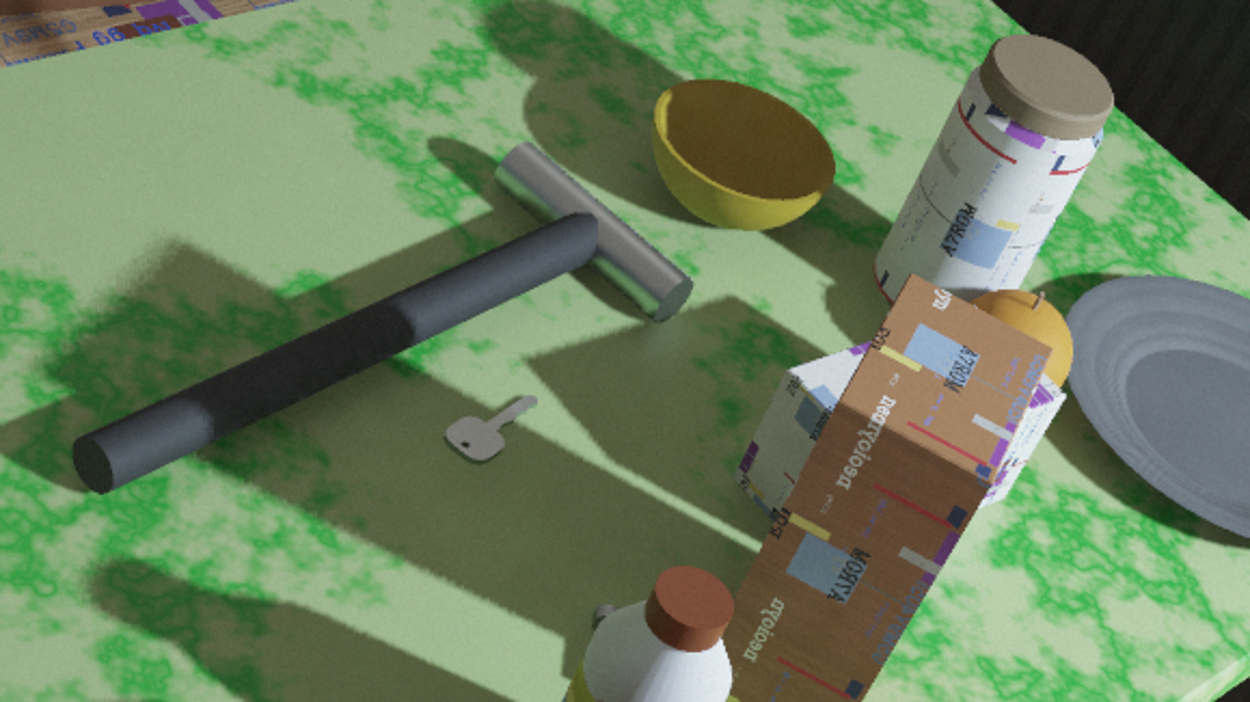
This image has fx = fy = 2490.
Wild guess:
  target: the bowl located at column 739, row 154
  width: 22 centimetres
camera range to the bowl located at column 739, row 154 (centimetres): 129.5
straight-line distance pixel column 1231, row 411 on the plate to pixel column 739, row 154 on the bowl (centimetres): 28.8
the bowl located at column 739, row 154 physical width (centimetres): 9.6
